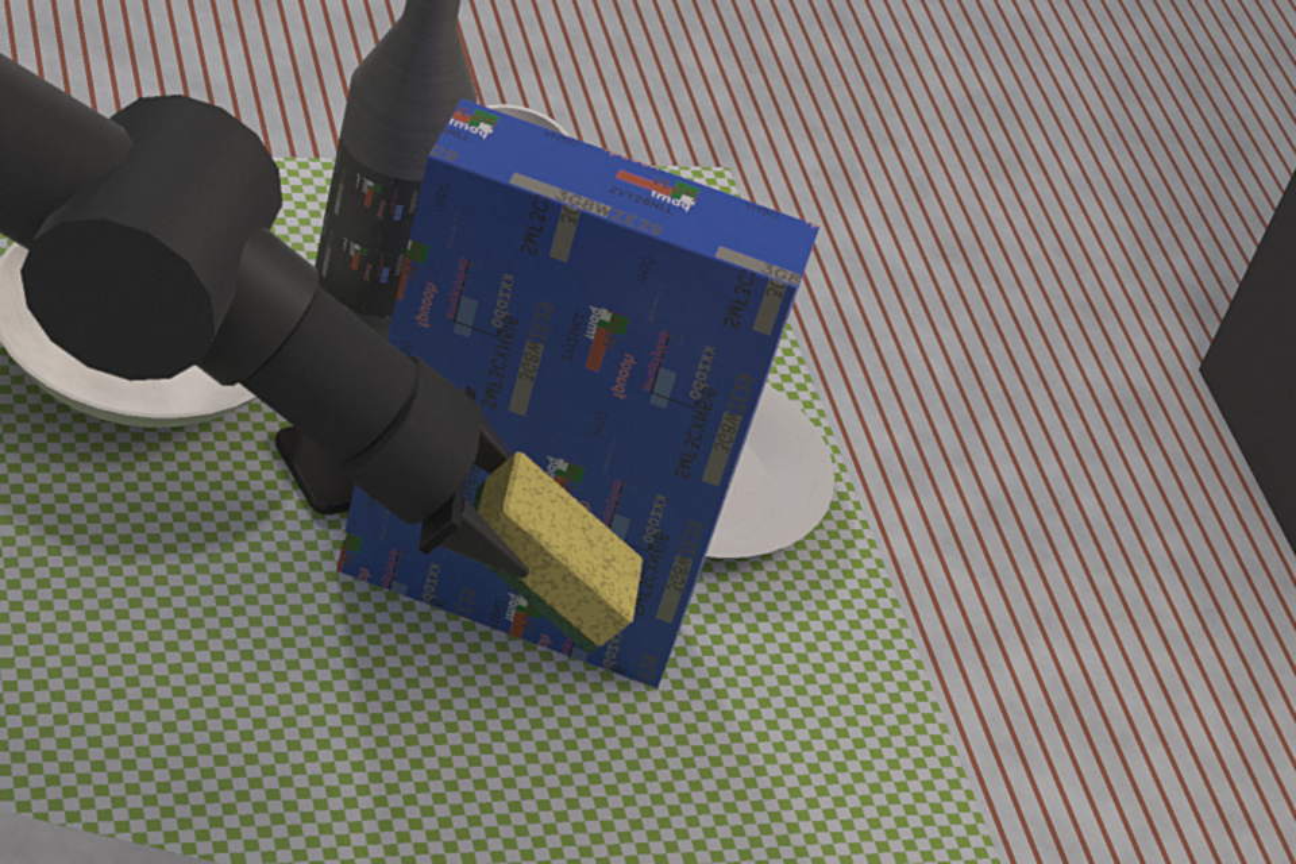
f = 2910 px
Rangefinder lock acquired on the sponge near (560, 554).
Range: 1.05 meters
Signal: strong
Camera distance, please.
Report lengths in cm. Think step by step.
Distance = 105.0 cm (given)
No estimate is needed, so the answer is 105.0 cm.
